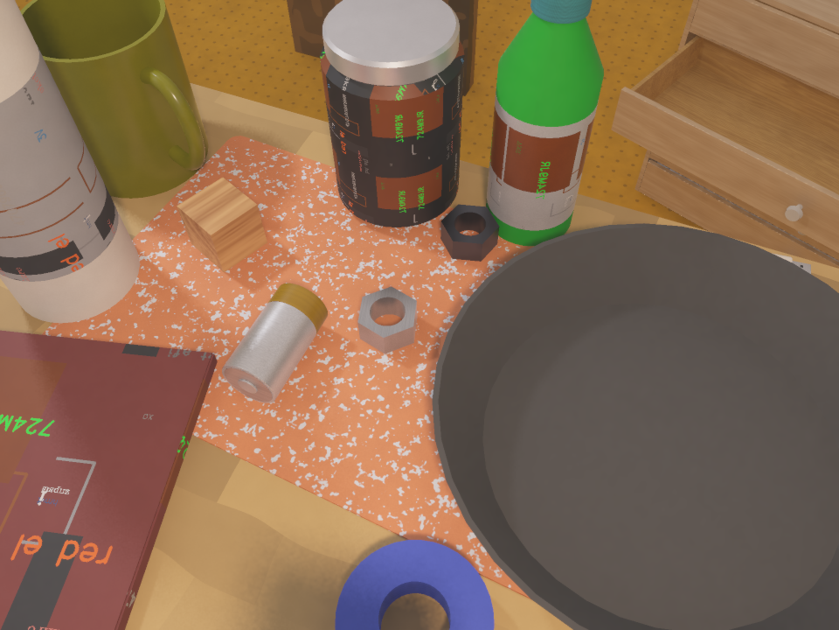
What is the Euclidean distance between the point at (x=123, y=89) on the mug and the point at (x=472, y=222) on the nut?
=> 9 inches.
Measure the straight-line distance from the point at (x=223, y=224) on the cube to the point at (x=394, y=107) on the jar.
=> 5 inches.
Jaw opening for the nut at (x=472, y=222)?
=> 1.4 inches.
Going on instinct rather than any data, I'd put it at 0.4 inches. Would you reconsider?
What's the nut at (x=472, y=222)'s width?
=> 1.4 inches.
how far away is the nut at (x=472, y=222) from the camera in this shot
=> 18.8 inches.
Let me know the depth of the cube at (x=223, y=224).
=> 17.4 inches.
